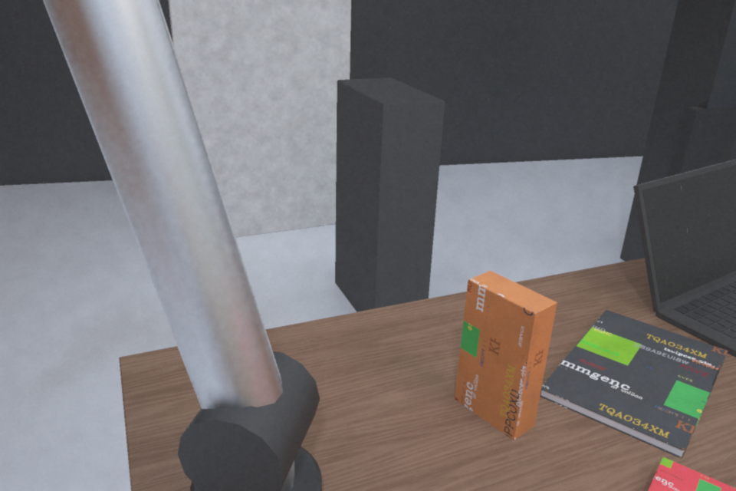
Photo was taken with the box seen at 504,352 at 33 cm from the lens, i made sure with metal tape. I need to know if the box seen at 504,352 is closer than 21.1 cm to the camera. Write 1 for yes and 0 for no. 0
